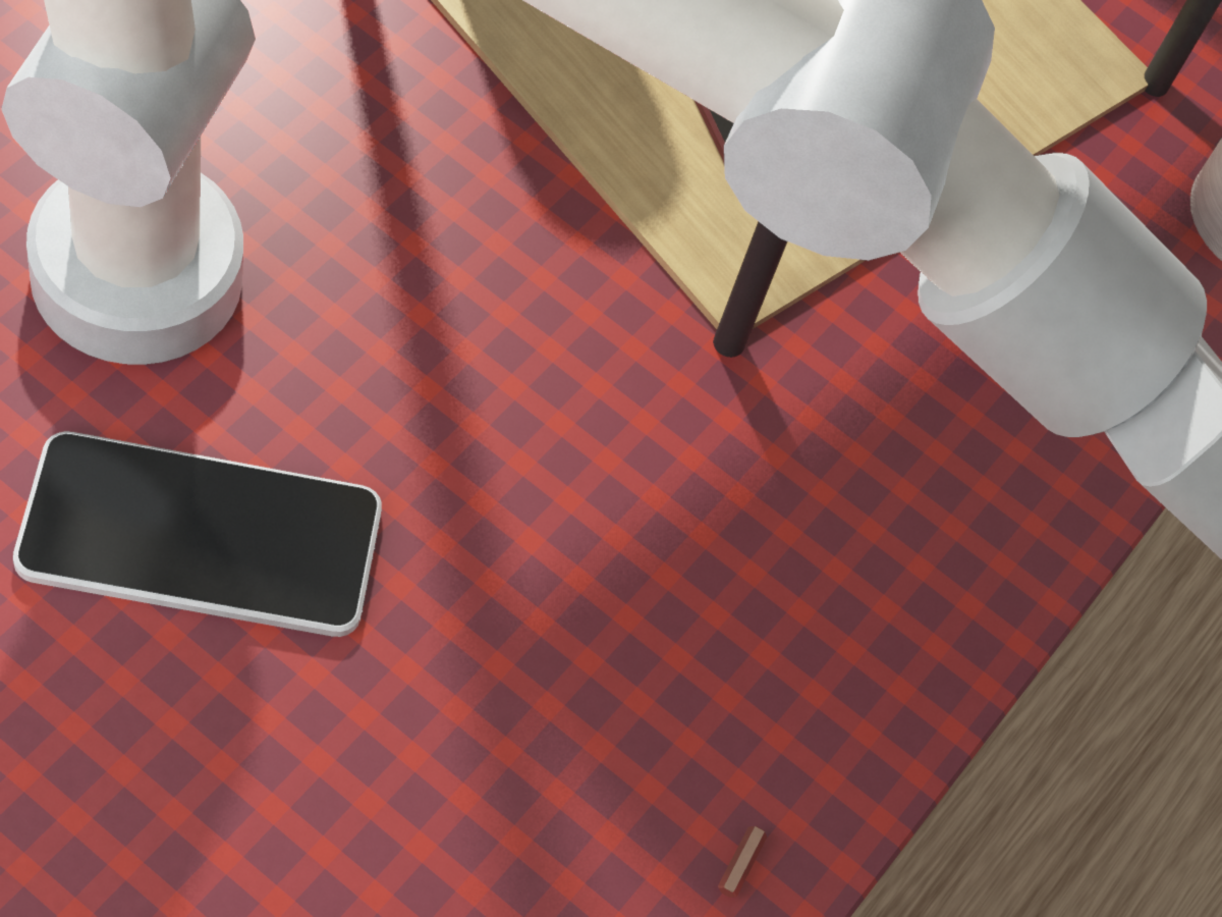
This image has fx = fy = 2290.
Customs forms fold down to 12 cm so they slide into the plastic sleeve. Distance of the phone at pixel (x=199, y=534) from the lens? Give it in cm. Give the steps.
Actual size ~ 14.3 cm
Edge pixels: (28, 502), (370, 566)
Apparent size = sqrt((370 - 28)**2 + (566 - 502)**2) = 348 px
Distance from the camera = focal length * actual size / apparent size = 2290 * 14.3 / 348 = 94.1 cm
